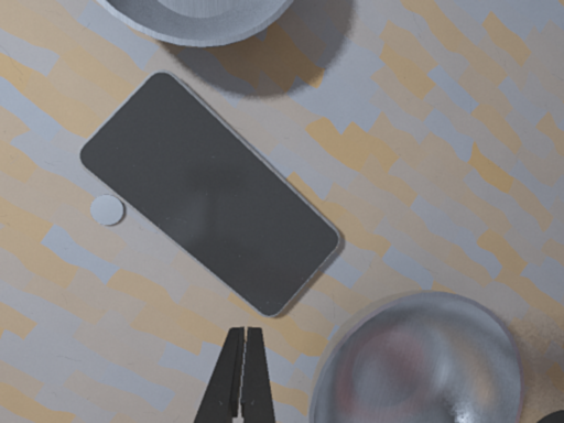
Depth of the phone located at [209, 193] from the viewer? Around 207 millimetres.
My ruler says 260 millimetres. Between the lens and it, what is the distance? The camera is 260 millimetres from the phone located at [209, 193].
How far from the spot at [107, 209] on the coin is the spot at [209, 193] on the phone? I get 78 millimetres.
